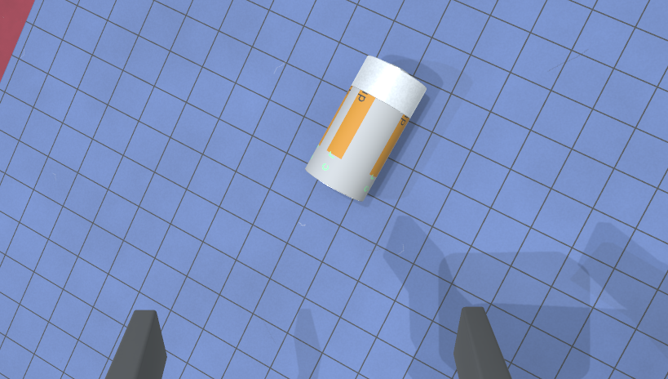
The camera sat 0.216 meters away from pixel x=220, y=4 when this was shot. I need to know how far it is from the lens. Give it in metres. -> 0.216 meters.
